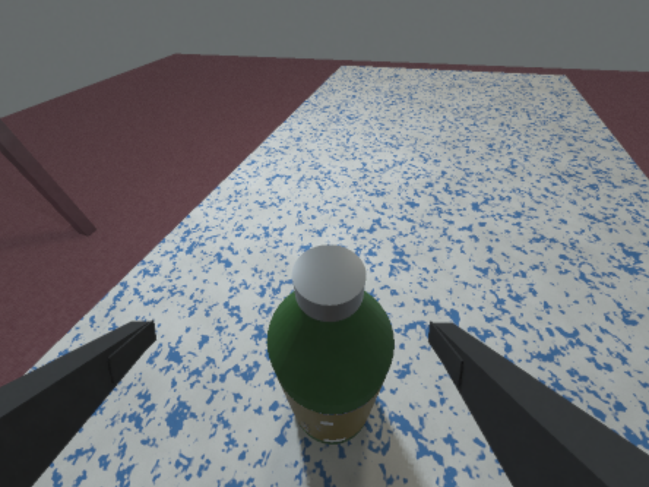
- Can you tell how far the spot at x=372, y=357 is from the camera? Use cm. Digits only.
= 12.8
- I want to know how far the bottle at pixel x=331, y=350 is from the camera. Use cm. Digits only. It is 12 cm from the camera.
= 12
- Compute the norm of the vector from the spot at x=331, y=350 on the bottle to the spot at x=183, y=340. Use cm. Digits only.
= 23.1
